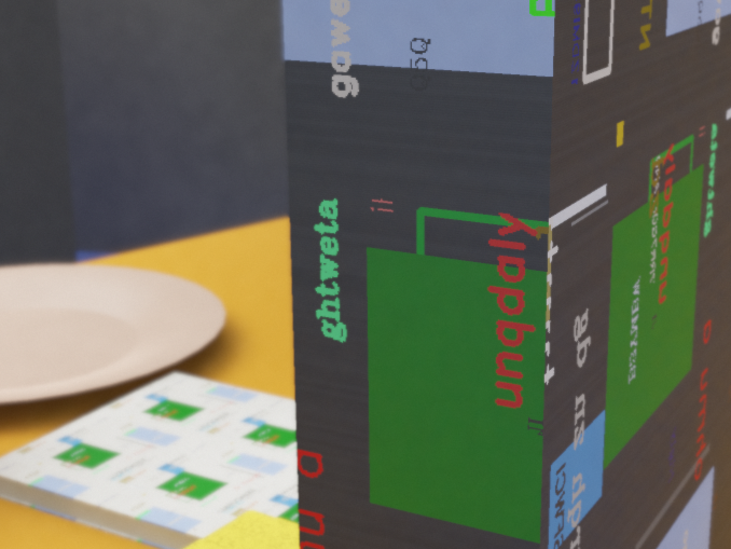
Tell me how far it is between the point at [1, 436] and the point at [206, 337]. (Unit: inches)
I get 5.3 inches.
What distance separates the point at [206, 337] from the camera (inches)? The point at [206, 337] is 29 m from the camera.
That 29 m doesn't fit this picture. I'd estimate 29.4 inches.
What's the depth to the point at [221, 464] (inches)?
Roughly 23.4 inches.
